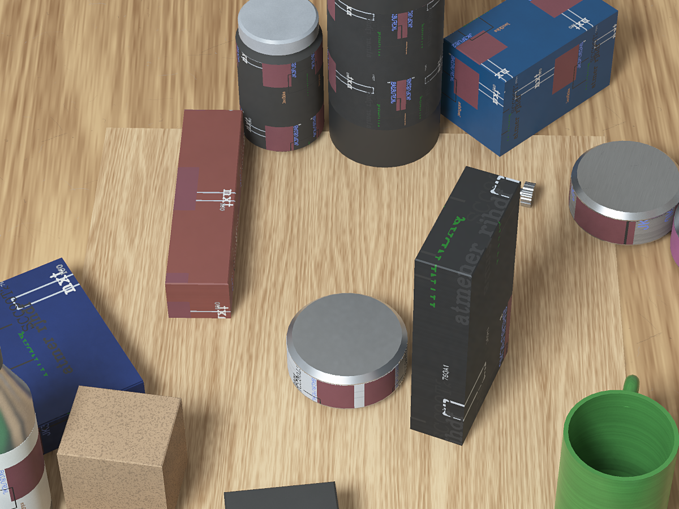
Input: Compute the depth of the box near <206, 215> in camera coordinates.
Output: 1.49 m
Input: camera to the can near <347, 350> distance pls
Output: 1.4 m
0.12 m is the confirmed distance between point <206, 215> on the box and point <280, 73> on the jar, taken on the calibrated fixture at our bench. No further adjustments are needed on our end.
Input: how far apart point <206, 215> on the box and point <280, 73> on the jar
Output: 0.12 m
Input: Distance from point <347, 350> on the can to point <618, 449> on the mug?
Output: 0.19 m
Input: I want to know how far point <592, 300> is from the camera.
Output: 1.43 m
